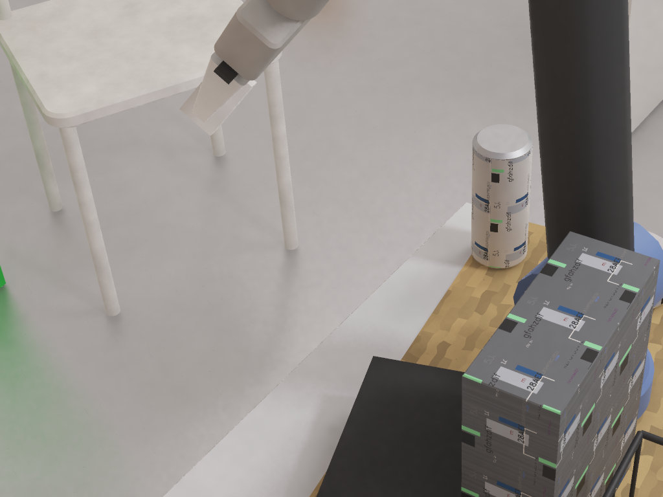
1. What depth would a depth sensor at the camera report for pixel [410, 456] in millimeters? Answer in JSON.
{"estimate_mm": 896}
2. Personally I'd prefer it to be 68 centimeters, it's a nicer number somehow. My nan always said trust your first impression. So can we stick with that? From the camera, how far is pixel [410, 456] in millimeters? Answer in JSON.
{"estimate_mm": 896}
